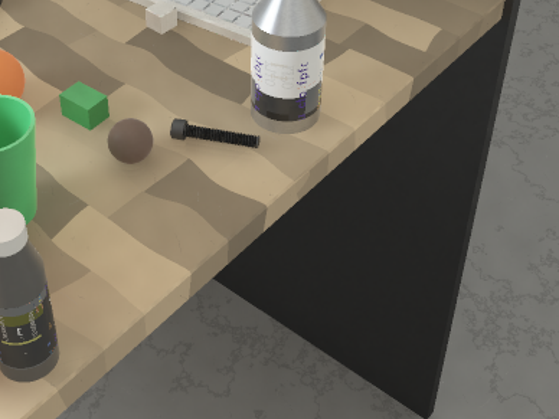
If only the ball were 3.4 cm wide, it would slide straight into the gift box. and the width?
3.7 cm

